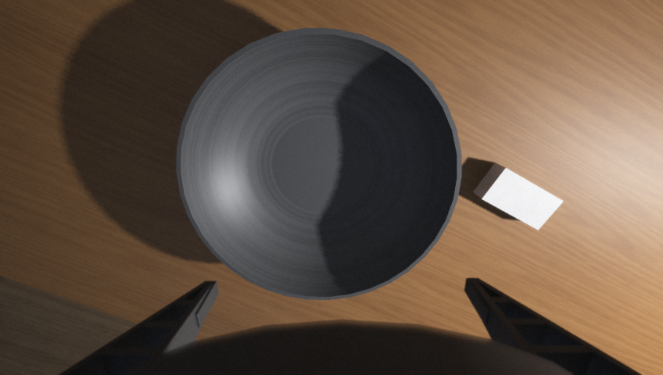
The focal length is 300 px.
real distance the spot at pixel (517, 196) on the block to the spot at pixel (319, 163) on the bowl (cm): 15.9
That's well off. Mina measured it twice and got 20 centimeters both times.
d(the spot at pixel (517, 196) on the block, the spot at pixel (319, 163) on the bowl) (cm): 20
